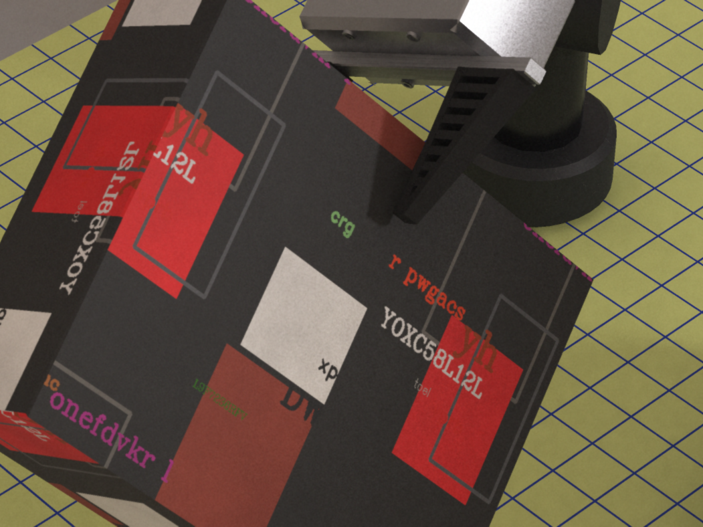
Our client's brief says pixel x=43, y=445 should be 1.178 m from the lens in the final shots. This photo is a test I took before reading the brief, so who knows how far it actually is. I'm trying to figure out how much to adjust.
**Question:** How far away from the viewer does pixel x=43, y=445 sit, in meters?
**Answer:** 0.967

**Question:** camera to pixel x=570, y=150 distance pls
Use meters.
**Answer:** 1.409

